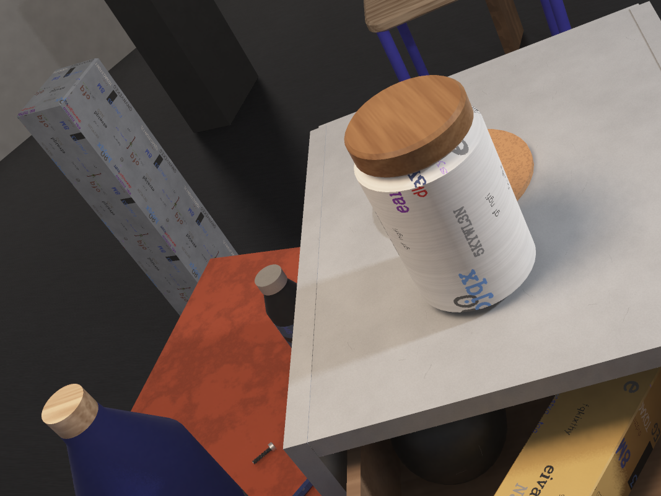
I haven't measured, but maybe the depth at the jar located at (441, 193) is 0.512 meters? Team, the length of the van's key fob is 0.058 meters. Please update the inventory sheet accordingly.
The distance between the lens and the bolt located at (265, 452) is 0.857 meters.
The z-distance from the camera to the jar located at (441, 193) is 0.405 meters.
